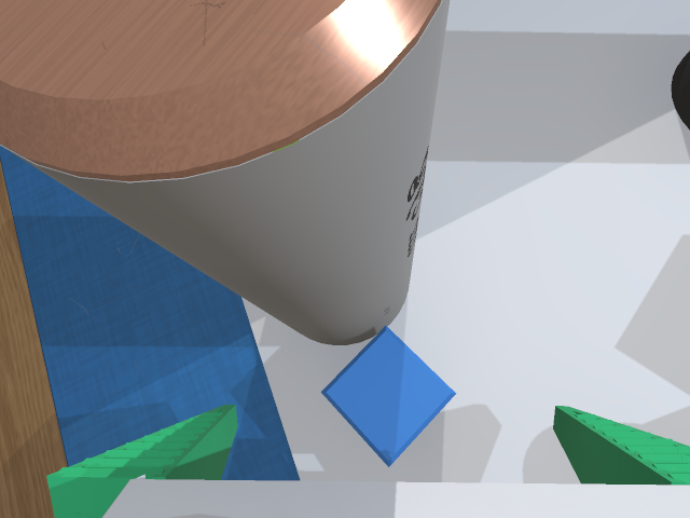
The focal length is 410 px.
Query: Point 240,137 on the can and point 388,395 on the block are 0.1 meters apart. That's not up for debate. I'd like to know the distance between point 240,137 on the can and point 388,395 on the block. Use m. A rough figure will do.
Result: Straight line: 0.1 meters.
